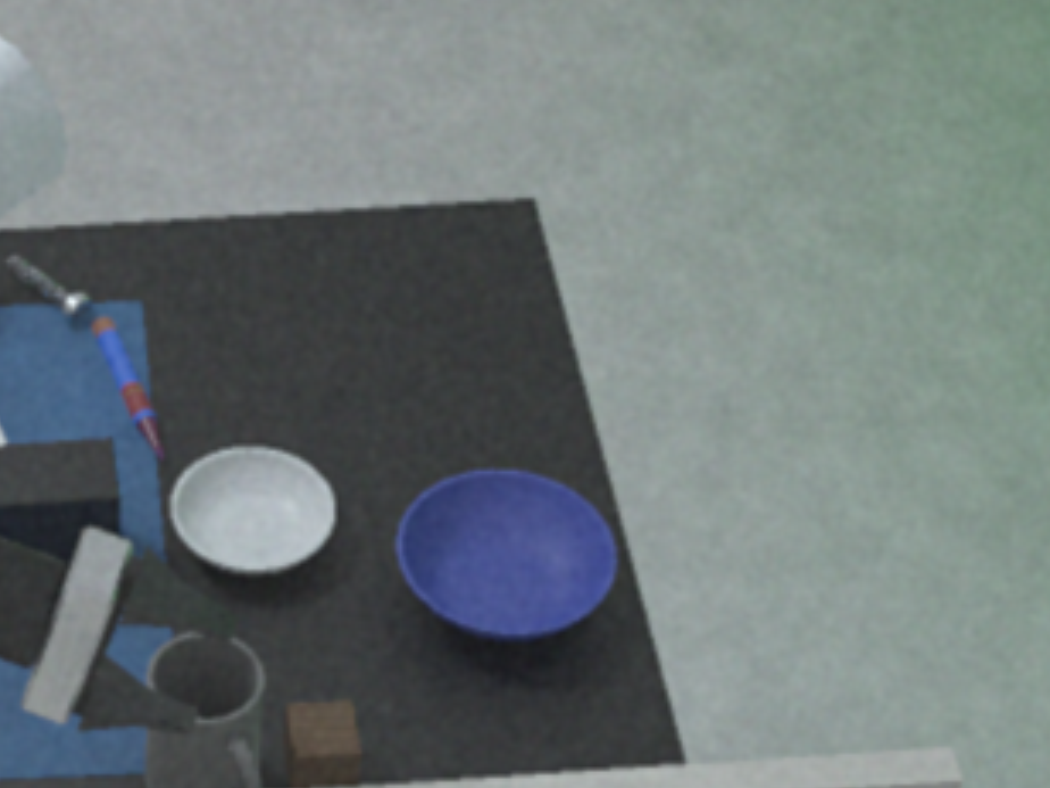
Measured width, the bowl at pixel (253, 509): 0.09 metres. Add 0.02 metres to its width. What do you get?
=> 0.11 metres
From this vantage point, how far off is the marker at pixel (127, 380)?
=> 1.87 metres
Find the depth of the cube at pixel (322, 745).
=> 1.66 metres
